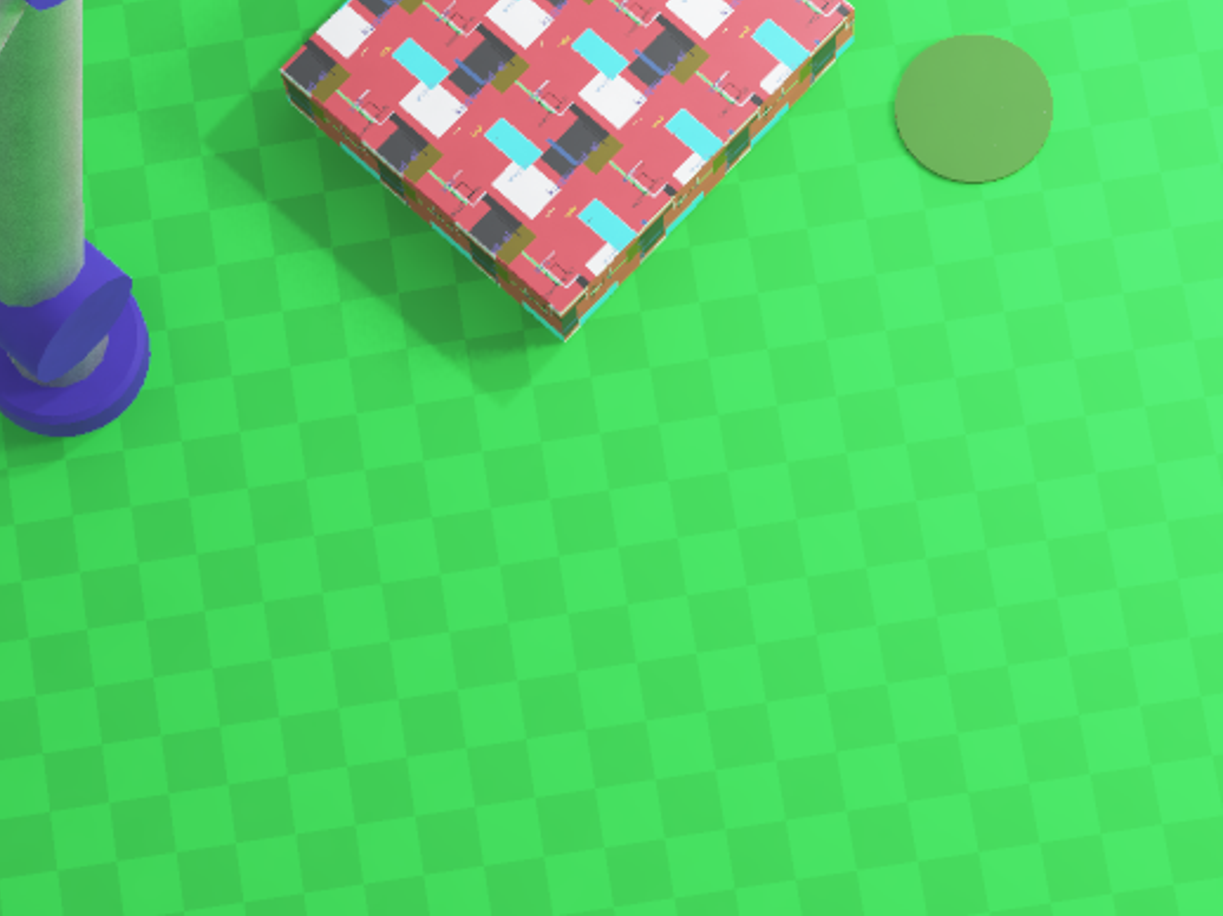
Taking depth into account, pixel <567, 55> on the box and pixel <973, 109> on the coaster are 0.24 m apart.
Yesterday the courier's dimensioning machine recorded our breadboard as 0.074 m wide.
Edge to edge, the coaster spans 0.09 m.
